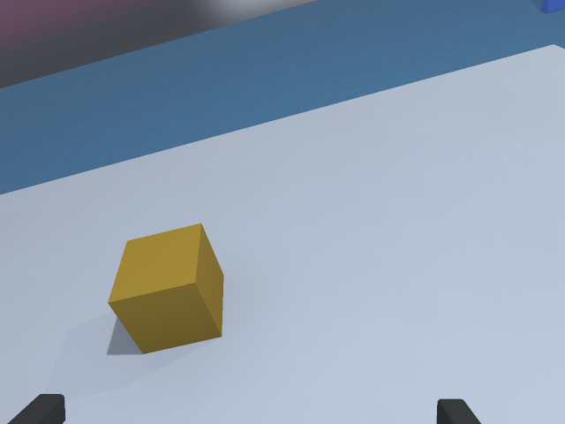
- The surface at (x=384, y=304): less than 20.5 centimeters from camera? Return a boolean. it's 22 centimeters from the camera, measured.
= false
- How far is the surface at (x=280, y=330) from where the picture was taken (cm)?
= 22.2
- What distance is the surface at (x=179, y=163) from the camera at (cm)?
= 39.4
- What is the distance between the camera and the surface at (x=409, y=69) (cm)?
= 293.3
